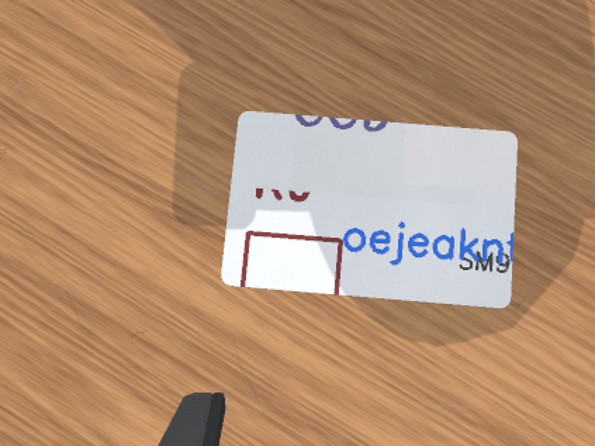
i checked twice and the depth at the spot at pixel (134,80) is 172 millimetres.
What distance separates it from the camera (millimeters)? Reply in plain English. Using the given value, 172 millimetres.
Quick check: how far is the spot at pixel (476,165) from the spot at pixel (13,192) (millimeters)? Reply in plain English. 105 millimetres
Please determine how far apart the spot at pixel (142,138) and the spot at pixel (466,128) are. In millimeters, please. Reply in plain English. 74 millimetres
